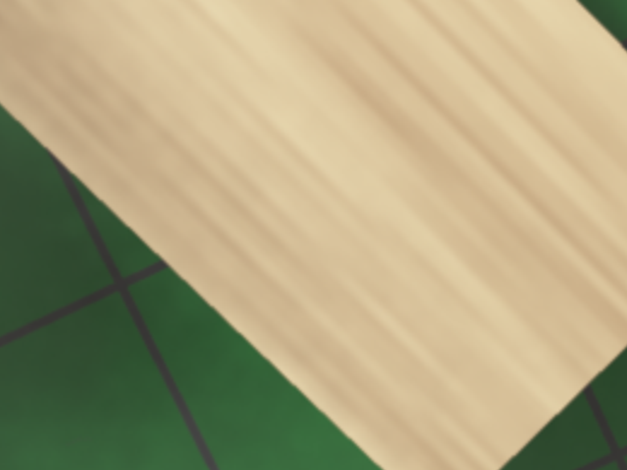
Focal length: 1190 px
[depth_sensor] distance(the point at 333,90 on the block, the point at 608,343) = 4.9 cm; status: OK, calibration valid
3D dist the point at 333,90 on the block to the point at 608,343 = 4.9 cm
